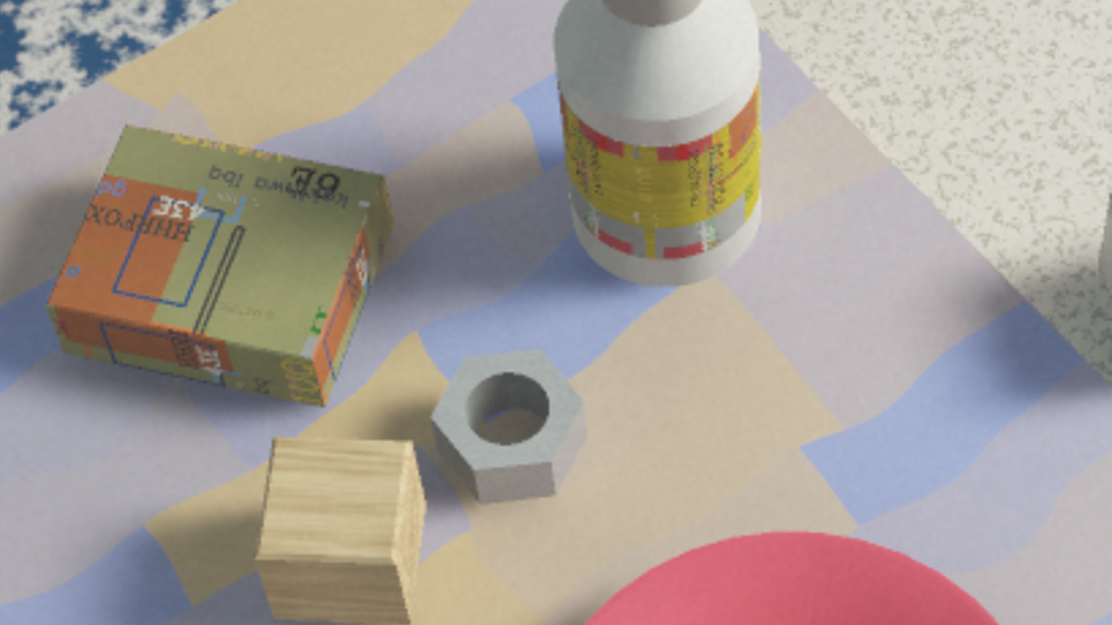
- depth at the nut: 33.2 in.
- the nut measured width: 1.7 in.
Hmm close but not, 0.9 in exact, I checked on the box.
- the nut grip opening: 0.9 in.
